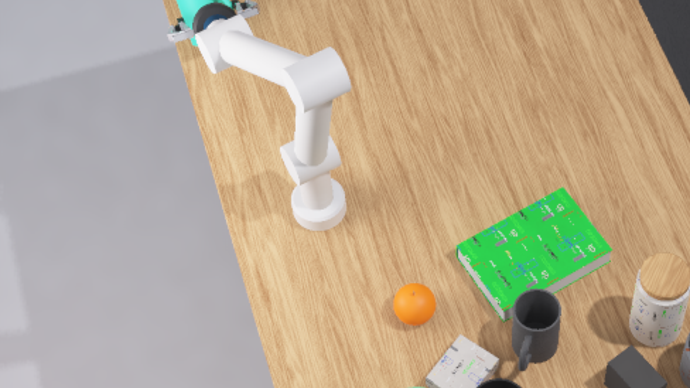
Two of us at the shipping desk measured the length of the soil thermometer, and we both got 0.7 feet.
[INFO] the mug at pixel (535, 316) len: 0.4 feet
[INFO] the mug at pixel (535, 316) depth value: 7.1 feet
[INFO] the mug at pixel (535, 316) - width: 0.2 feet
